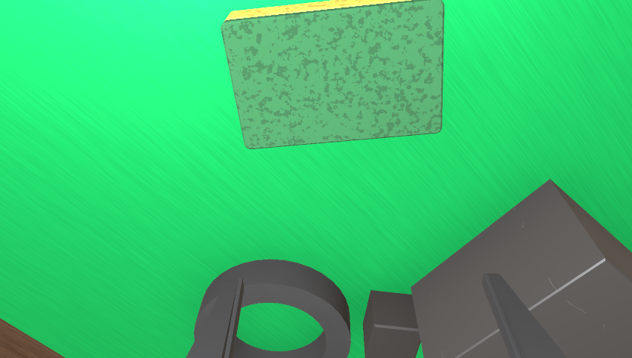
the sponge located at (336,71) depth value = 9.9 inches
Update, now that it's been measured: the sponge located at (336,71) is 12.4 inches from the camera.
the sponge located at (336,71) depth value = 12.4 inches
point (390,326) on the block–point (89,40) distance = 12.2 inches
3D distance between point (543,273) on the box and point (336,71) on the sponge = 7.5 inches
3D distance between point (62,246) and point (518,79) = 15.1 inches
